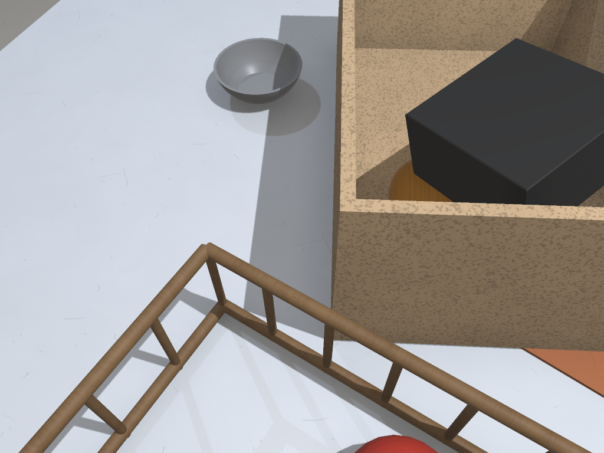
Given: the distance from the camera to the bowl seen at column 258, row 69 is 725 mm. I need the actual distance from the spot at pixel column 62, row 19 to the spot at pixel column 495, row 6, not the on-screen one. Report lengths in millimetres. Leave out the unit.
636
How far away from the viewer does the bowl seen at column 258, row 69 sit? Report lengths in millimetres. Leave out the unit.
725
